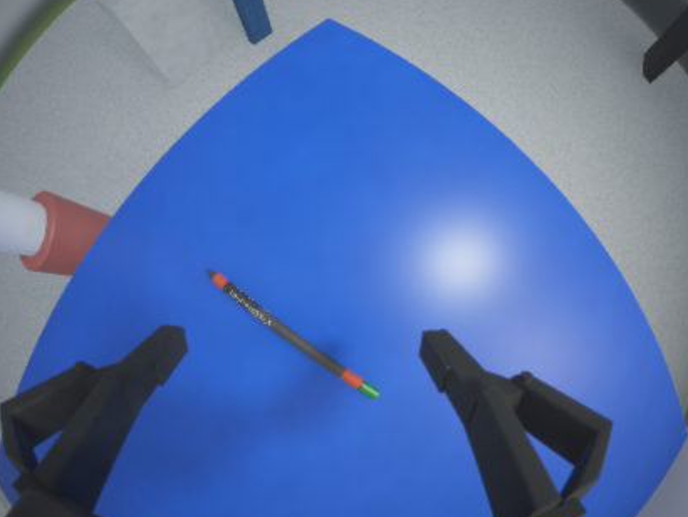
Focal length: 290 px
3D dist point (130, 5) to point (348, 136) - 120.9 cm
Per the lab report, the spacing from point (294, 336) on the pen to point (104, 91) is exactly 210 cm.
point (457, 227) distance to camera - 21.3 cm
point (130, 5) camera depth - 62.4 cm
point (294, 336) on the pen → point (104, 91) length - 210 cm
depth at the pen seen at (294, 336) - 19.7 cm
